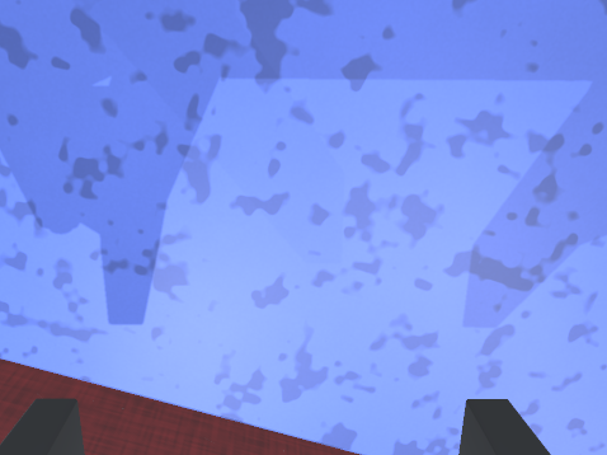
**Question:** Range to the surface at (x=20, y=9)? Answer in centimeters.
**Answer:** About 10.7 cm.

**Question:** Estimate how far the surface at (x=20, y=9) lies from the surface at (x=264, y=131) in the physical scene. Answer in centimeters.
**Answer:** About 5.5 cm.

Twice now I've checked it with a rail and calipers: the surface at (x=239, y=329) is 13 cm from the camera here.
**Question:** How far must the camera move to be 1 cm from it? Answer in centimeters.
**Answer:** 12 cm.

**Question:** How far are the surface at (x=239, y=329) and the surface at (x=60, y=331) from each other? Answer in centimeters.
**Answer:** About 4.4 cm.

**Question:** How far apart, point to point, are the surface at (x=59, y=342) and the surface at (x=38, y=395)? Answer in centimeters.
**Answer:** About 38.9 cm.

